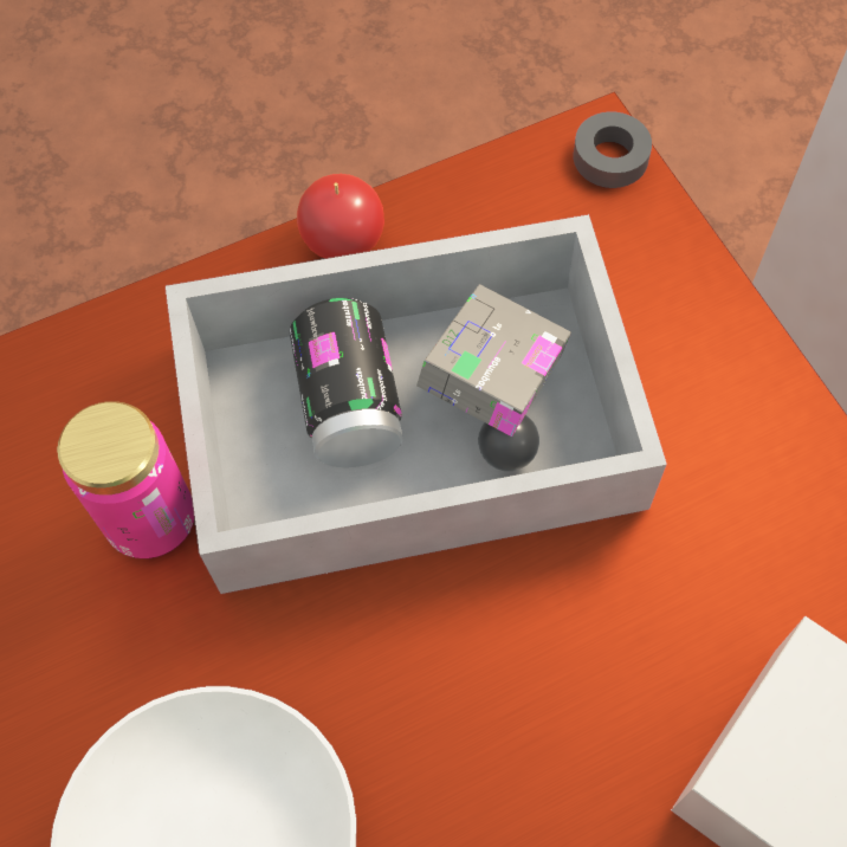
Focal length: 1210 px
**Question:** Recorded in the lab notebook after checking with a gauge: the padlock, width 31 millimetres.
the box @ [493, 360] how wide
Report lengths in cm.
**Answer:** 7.6 centimeters

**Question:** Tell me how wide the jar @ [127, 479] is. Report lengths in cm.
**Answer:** 5.9 centimeters

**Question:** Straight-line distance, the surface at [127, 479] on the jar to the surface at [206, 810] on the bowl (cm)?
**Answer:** 21.2 centimeters

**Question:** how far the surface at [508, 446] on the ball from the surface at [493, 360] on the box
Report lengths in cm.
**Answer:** 5.9 centimeters

